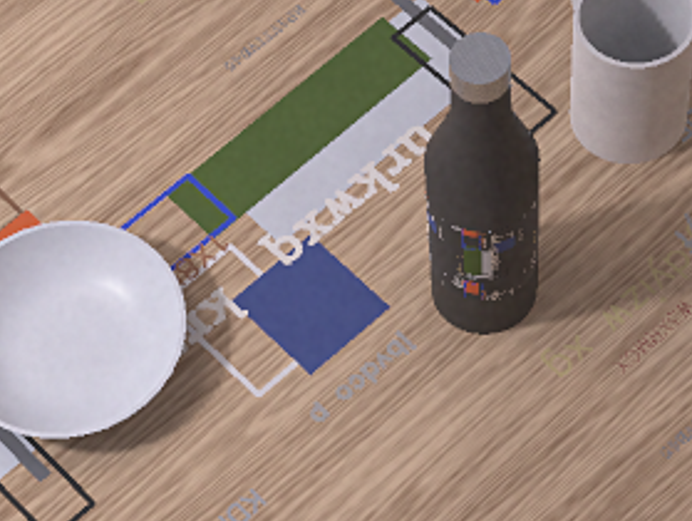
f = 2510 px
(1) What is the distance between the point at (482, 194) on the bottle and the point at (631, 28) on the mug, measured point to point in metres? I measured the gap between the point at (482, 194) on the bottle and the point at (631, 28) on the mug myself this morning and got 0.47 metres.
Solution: I get 0.47 metres.
